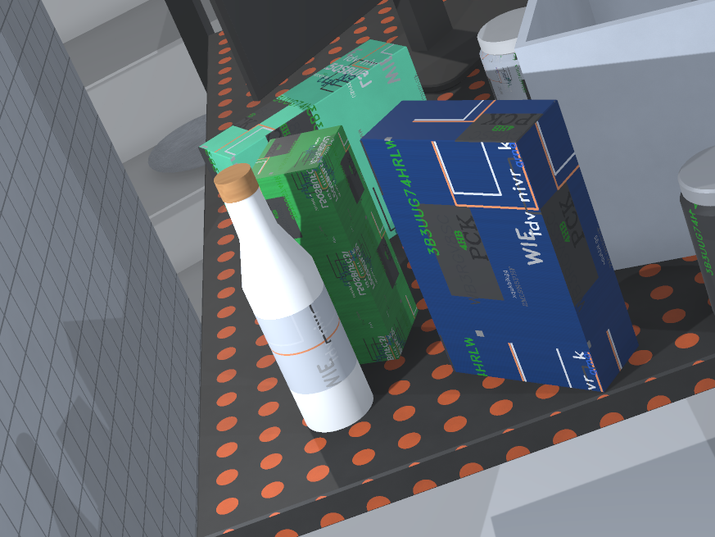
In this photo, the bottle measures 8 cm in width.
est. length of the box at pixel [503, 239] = 32 cm
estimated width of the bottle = 8 cm
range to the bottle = 161 cm
